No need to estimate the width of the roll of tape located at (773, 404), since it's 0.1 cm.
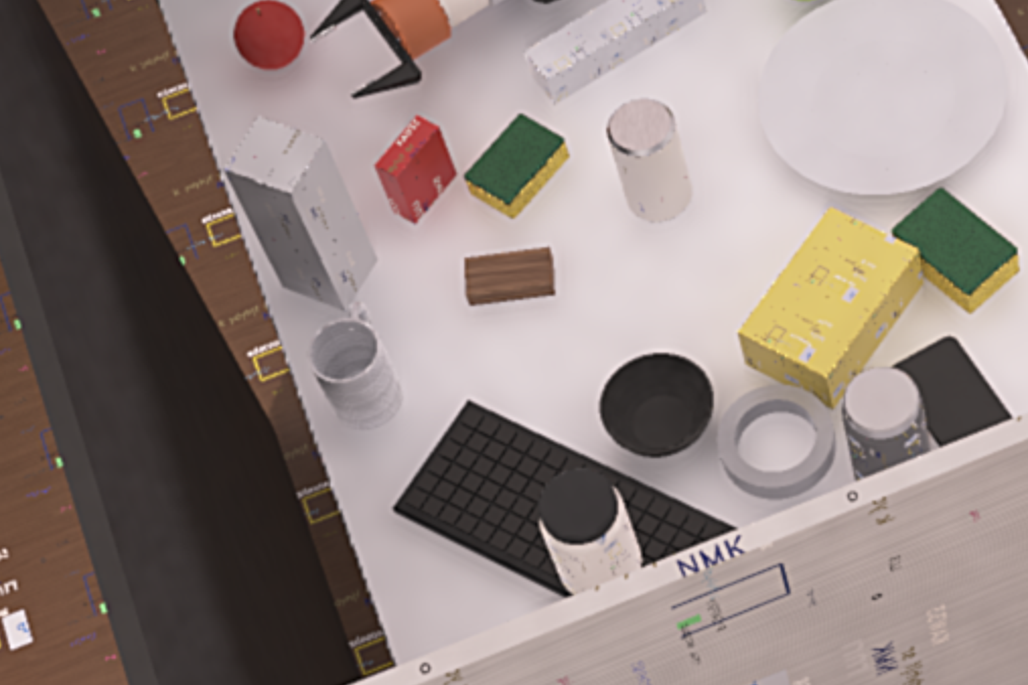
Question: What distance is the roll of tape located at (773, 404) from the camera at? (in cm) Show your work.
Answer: 0.1 cm can't be right, so I'll go by the picture.
Actual size ≈ 10.7 cm
Edges: (718, 441), (834, 441)
Size in the image = 834 - 718 = 116 px
Focal length ≈ 2940 px
Depth = focal length * actual size / size in the image = 2940 * 10.7 / 116 = 271.2 cm
